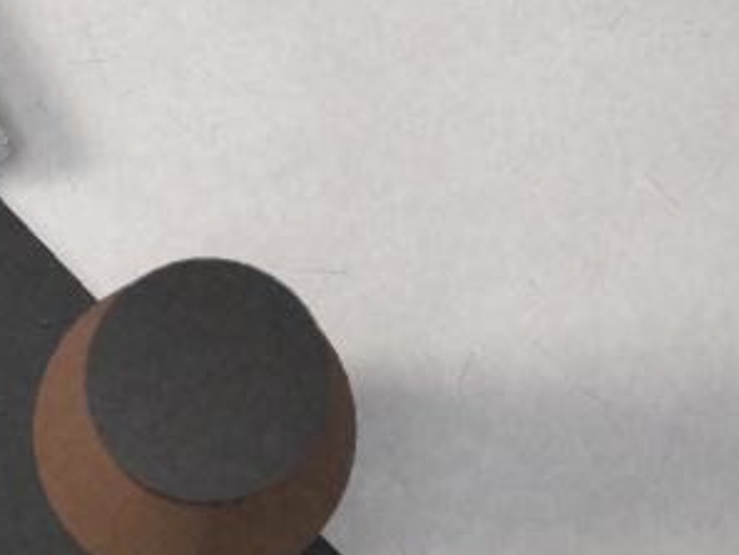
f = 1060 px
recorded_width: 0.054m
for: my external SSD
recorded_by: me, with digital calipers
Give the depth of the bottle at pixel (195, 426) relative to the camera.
about 0.125m

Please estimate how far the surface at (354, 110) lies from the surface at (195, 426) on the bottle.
about 0.207m

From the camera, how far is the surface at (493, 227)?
about 0.319m

